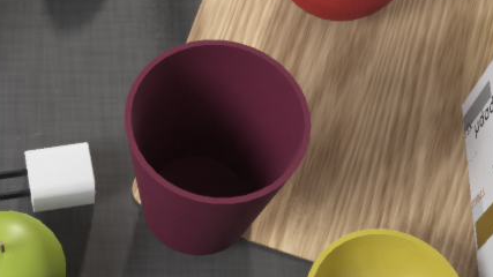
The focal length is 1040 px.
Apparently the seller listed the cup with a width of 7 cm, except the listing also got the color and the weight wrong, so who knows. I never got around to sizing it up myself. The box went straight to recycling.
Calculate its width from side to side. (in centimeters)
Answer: 8.6
